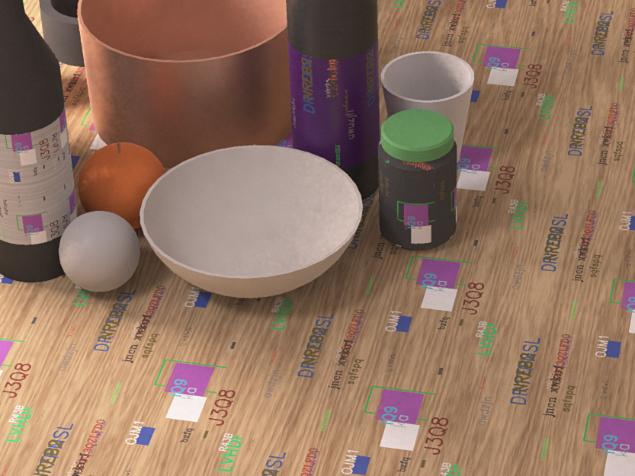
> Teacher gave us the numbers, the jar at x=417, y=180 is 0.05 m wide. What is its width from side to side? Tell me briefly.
You said it's 0.05 m.
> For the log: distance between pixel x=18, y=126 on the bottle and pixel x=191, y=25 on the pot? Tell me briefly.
It comes to 0.3 m.
